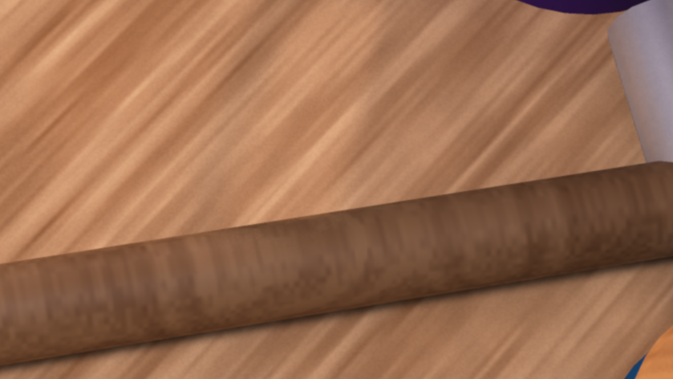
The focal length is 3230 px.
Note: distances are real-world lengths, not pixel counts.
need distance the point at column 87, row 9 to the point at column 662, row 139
About 158 millimetres.
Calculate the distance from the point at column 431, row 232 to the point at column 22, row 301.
roughly 104 millimetres
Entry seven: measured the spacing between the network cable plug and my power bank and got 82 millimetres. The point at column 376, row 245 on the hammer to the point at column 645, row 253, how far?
Roughly 72 millimetres.
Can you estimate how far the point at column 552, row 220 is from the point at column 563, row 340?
approx 33 millimetres
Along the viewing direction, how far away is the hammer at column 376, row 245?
812 millimetres from the camera.
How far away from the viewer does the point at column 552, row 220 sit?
Around 820 millimetres.
